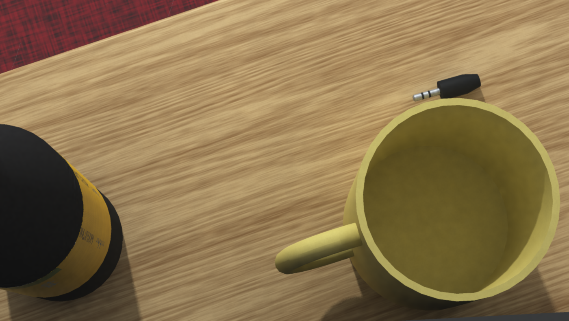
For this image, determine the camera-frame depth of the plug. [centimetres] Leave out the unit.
57
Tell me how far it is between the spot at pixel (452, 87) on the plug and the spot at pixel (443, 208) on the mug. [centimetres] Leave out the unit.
6
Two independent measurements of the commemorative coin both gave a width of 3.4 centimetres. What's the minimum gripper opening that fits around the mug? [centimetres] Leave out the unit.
7.8
